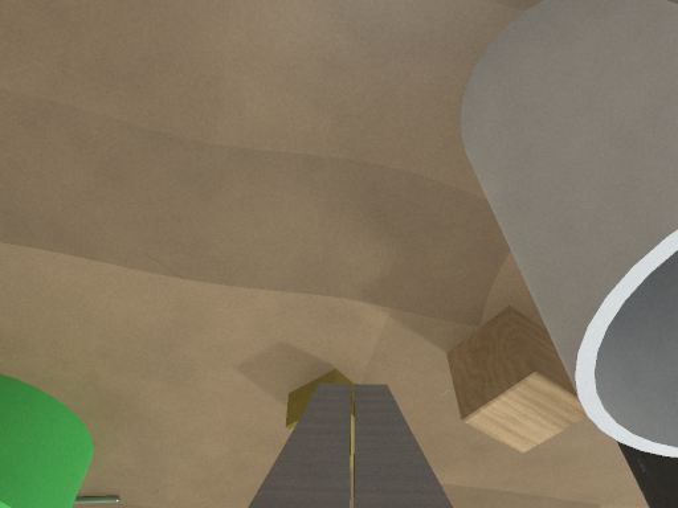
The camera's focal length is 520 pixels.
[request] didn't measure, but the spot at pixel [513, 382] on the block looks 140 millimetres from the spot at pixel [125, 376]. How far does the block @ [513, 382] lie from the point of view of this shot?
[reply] Around 181 millimetres
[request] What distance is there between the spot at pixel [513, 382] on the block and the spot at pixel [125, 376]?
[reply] Around 162 millimetres
